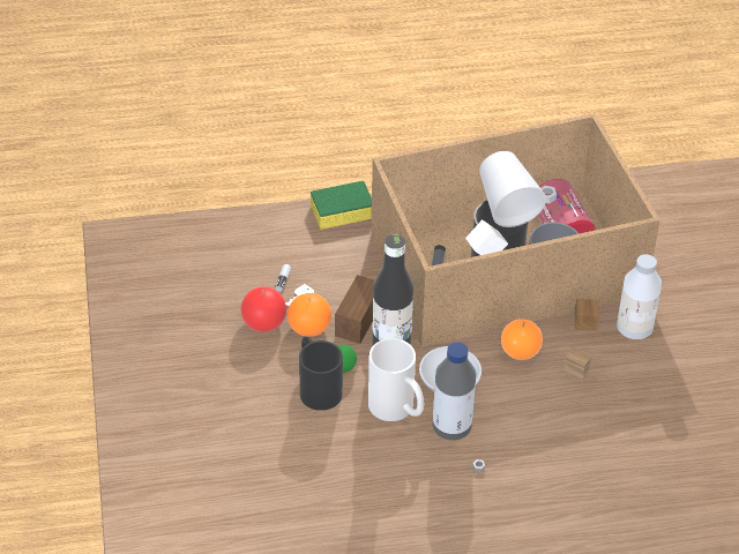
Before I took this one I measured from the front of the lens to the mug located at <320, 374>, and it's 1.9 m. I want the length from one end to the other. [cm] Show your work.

Distance = 190.0 cm (as stated)
Edge pixels: (321, 341), (321, 410)
Span in the image = 410 - 341 = 69 px
Focal length: about 1770 px
Real span = distance * span in the image / focal length = 190.0 * 69 / 1770 = 7.4 cm
